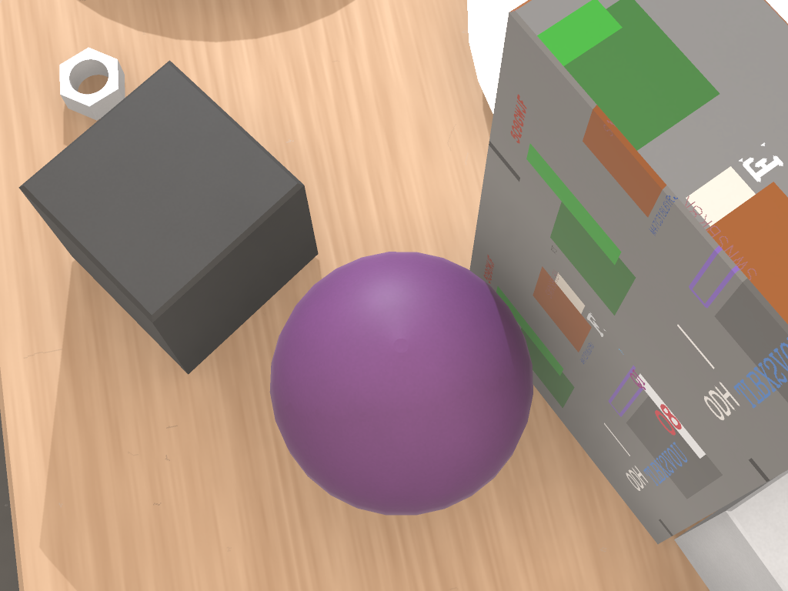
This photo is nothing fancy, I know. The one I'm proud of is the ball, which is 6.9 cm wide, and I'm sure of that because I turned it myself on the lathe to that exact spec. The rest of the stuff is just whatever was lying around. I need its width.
6.9 cm.
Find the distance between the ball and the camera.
28.4 cm.
